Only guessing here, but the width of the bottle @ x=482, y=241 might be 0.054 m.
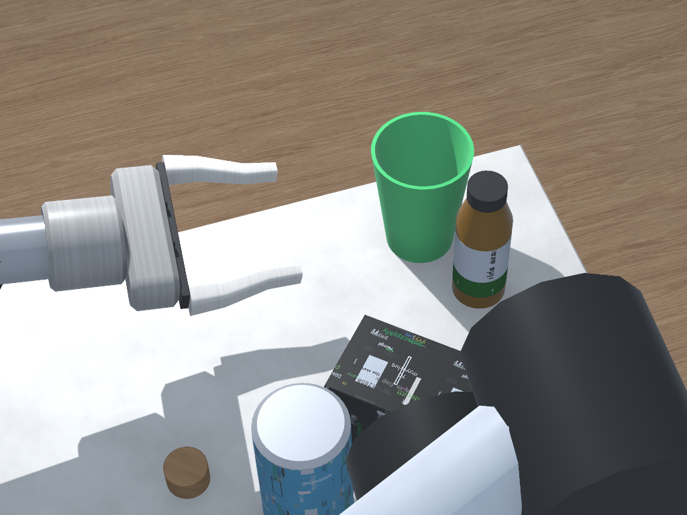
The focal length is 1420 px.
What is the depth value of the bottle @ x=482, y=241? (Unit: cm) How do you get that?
Physical size ~ 4.2 cm
Edge pixels: (455, 237), (510, 241)
Apparent size = sqrt((510 - 455)**2 + (241 - 237)**2) = 55 px
Depth = focal length * physical size / apparent size = 1420 * 4.2 / 55 = 108.4 cm
